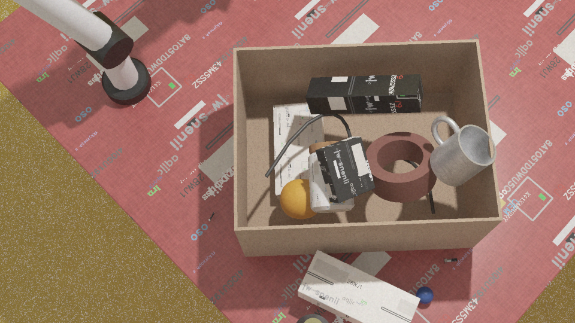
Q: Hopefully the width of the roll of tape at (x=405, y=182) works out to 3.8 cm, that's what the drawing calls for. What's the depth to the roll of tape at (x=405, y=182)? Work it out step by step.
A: Physical size ~ 9.4 cm
Endpoints: (371, 170), (429, 163)
Size in the image = sqrt((429 - 371)**2 + (170 - 163)**2) = 58 px
Focal length ~ 760 px
Distance from the camera = focal length * physical size / size in the image = 760 * 9.4 / 58 = 123.2 cm
